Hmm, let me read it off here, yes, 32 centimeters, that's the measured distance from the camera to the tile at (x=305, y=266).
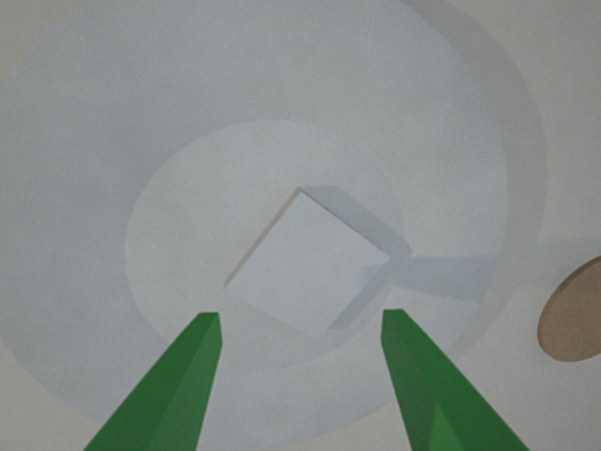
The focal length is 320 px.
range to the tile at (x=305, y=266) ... 32 centimeters.
